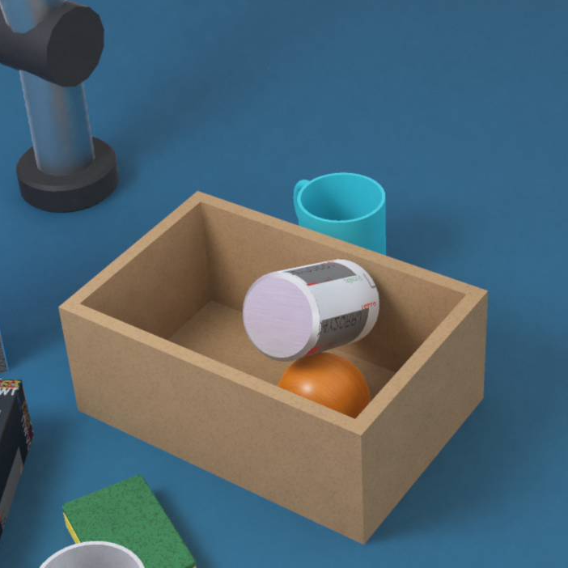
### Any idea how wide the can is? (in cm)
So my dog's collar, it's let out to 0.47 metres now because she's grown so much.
7.2

